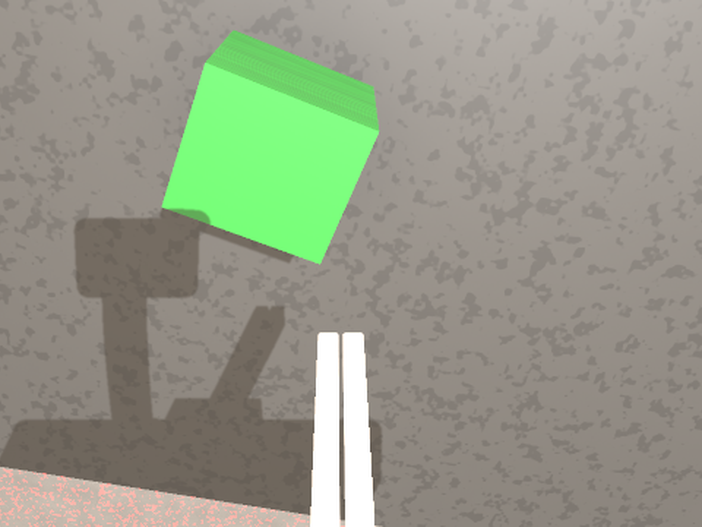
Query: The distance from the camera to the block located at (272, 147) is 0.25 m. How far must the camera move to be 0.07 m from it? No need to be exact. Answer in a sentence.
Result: It works out to 0.18 m.
